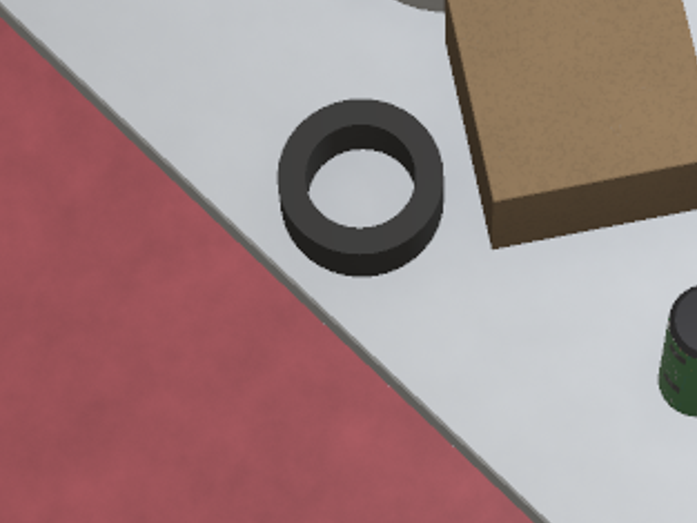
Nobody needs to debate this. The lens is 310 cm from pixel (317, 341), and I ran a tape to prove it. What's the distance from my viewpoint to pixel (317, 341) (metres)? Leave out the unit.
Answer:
3.1
